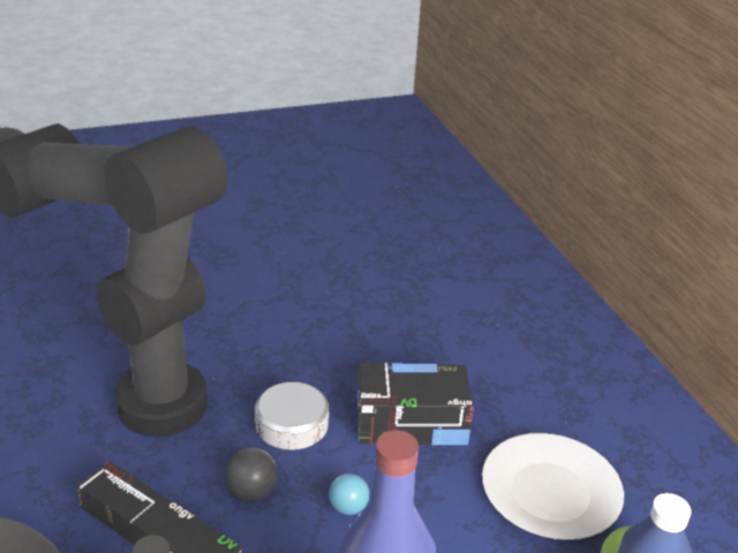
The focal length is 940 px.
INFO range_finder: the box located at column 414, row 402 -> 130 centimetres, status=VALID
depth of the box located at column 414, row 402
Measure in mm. 1300 millimeters.
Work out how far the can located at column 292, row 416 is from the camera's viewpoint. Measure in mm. 1312 millimeters.
